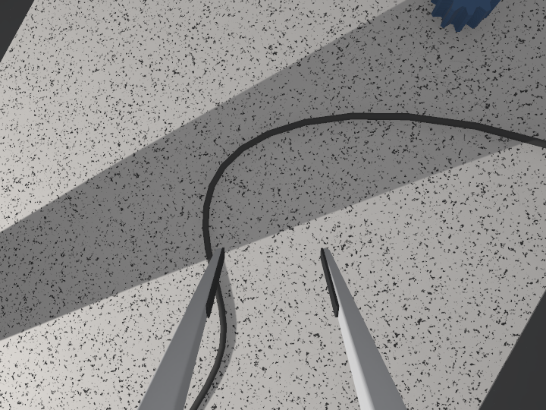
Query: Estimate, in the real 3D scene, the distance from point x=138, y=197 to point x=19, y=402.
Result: 209 mm
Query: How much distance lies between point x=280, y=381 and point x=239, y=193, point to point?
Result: 154 mm
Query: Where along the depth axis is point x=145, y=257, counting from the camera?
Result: 274 mm
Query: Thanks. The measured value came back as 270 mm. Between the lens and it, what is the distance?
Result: 270 mm
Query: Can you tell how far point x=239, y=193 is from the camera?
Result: 263 mm
